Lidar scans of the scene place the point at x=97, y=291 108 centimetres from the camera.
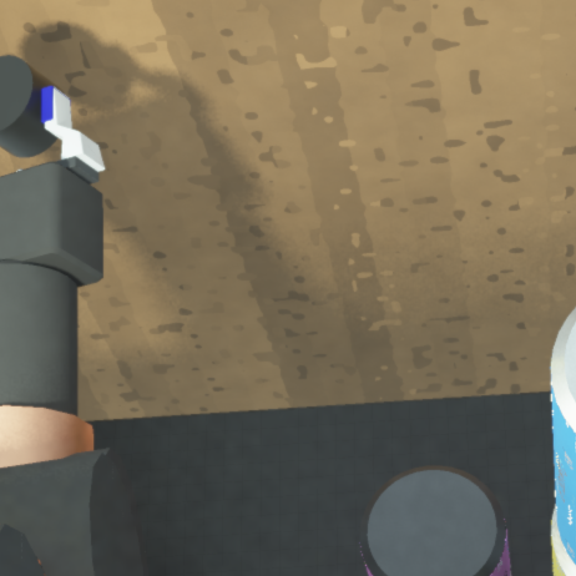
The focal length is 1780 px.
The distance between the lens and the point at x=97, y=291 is 108 centimetres.
